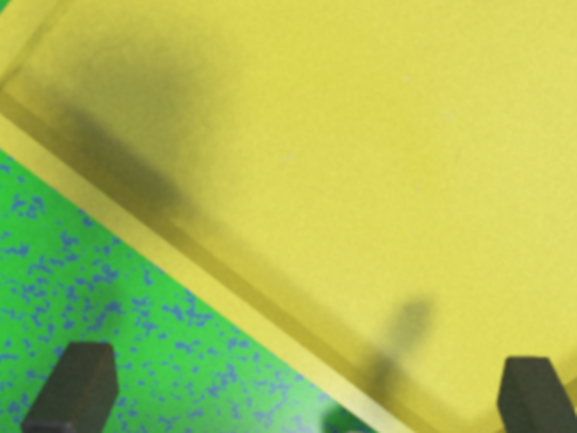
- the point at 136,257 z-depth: 16.1 cm
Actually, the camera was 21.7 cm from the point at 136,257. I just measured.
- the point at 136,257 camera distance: 21.7 cm
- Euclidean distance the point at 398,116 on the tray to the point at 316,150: 2.8 cm
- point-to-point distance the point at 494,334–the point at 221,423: 11.6 cm
